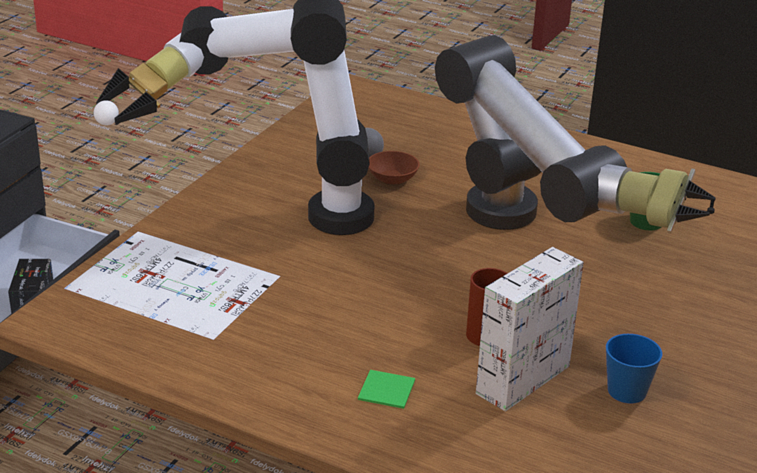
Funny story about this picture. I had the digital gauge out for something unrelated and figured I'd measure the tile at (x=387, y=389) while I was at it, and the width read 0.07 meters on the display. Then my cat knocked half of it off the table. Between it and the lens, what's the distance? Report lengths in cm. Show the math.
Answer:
Physical span = 7.0 cm (from the question)
Edge pixels: (364, 384), (409, 393)
Span in the image = √((409 - 364)² + (393 - 384)²) = 46 px
Focal length ≈ 1290 px
Distance = focal length · physical span / span in the image = 1290 · 7.0 / 46 = 196.3 cm
